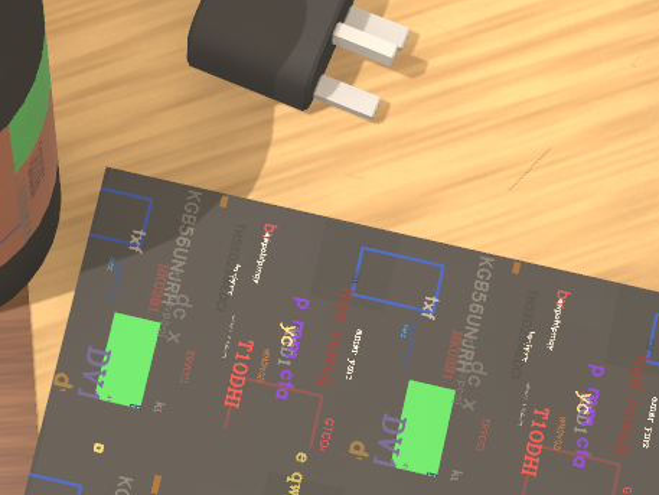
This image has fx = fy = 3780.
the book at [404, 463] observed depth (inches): 40
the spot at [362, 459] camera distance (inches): 40
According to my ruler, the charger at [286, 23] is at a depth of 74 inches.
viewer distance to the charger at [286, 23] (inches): 74
